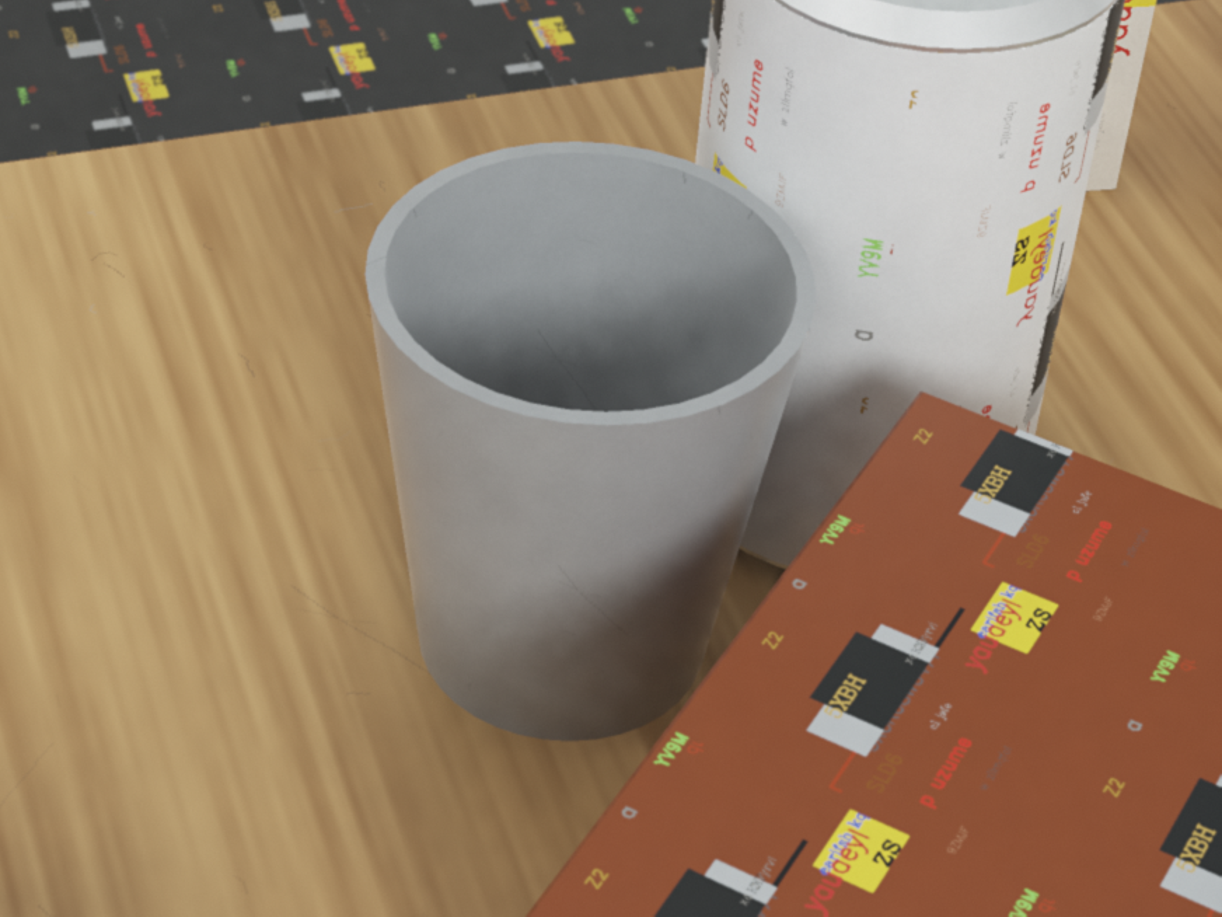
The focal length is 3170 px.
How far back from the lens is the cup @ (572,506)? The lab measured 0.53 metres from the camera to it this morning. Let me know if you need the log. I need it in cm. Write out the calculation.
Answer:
Depth ≈ 53.0 cm, as given
So the depth is 53.0 cm.
